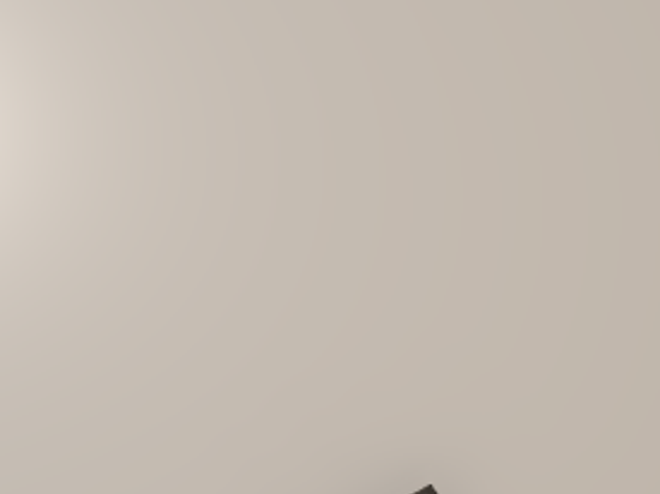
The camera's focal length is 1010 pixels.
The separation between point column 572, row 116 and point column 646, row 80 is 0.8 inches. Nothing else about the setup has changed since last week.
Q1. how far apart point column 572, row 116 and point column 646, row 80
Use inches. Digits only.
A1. 0.8

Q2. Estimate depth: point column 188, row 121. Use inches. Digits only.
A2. 10.6

